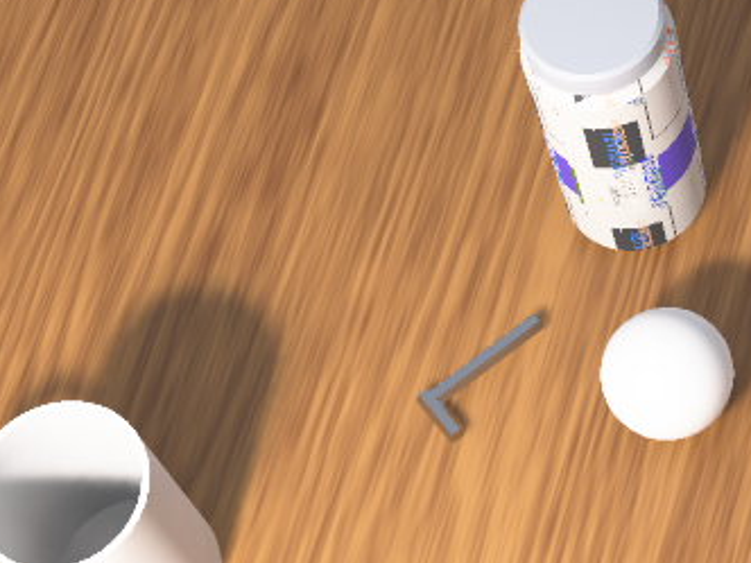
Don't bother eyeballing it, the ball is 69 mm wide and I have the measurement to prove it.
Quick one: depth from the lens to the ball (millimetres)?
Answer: 1294
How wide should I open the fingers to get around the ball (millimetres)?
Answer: 69
